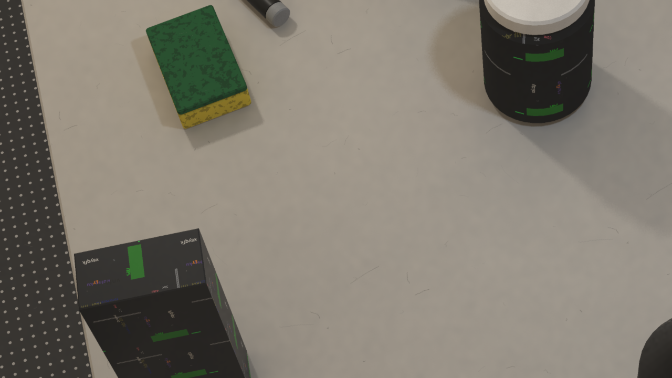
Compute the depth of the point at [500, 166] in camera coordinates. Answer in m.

1.17 m.

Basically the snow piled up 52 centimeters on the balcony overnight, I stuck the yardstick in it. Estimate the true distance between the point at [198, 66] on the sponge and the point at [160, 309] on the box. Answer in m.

I get 0.307 m.

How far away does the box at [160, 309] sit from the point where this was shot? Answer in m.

Close to 0.959 m.

